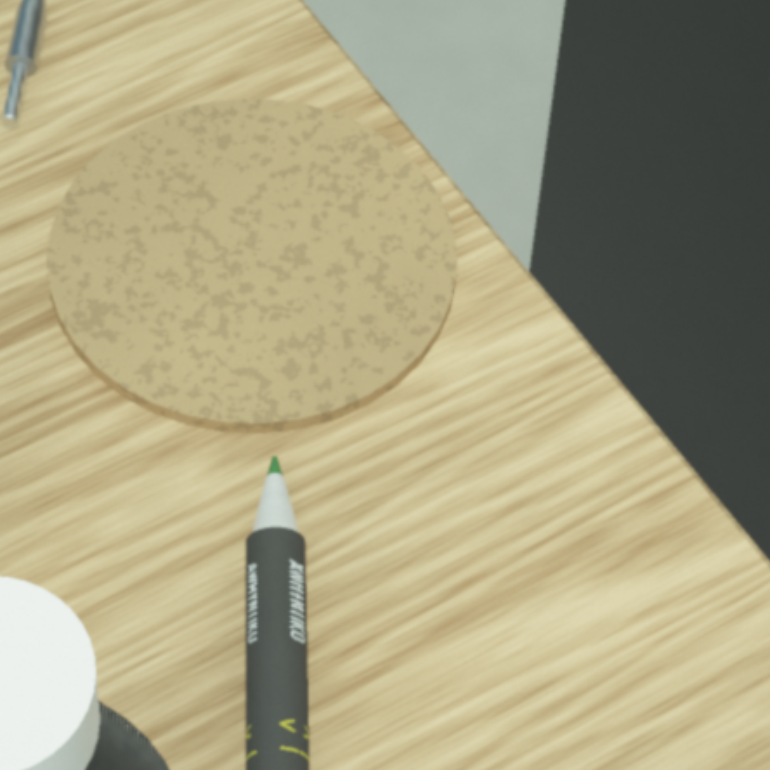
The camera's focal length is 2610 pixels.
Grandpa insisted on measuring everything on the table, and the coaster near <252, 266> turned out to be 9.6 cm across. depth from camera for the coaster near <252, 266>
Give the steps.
True size = 9.6 cm (your figure)
Opposite edges: (47, 266), (455, 266)
Size in the image = 455 - 47 = 408 px
Depth = focal length × true size / size in the image = 2610 × 9.6 / 408 = 61.4 cm
